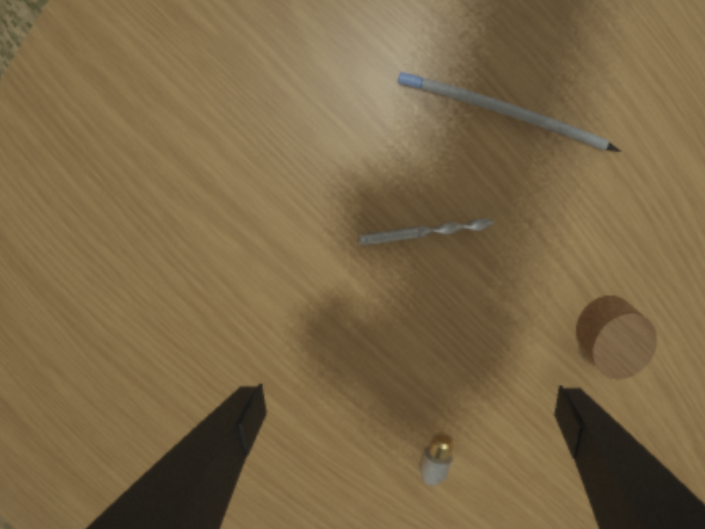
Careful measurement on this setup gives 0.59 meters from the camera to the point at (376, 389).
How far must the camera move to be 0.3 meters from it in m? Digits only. 0.29
